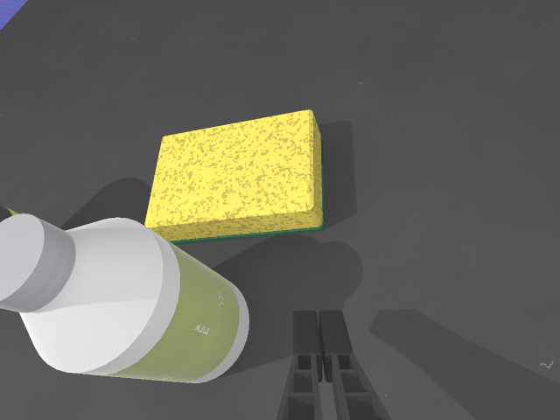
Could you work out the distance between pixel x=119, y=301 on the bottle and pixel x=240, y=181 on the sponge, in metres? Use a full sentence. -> The vector from pixel x=119, y=301 on the bottle to pixel x=240, y=181 on the sponge has a length of 0.11 m.
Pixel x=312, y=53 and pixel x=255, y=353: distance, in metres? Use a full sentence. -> The direct distance between pixel x=312, y=53 and pixel x=255, y=353 works out to 0.226 m.
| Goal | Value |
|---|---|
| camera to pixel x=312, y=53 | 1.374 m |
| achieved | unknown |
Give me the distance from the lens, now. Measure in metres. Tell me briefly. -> Pixel x=312, y=53 has a depth from the camera of 0.303 m.
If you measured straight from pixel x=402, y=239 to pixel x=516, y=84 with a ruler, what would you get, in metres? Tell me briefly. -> From pixel x=402, y=239 to pixel x=516, y=84 it is 0.124 m.
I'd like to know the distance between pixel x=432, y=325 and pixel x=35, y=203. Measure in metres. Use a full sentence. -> In the real scene, pixel x=432, y=325 and pixel x=35, y=203 are separated by 0.322 m, point to point.
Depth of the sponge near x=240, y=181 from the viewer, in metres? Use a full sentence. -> The z-distance from the camera to the sponge near x=240, y=181 is 0.228 m.
